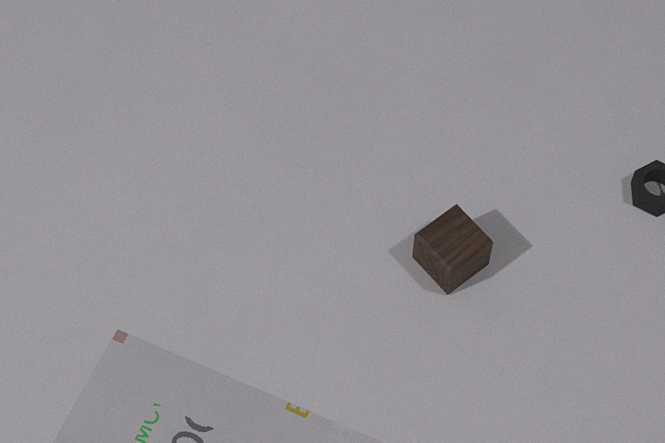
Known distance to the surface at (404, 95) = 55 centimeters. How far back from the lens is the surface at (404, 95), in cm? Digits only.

55

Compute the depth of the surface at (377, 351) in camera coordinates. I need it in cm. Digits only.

49.9

